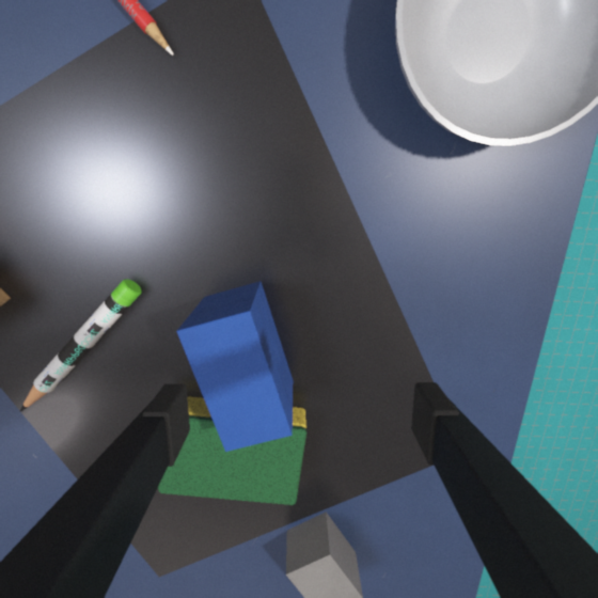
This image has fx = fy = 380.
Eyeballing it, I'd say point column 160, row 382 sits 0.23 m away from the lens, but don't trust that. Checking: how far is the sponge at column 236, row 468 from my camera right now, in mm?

294 millimetres

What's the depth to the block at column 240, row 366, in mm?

226 millimetres

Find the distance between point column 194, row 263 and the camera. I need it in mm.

279 millimetres

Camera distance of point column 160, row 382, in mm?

308 millimetres

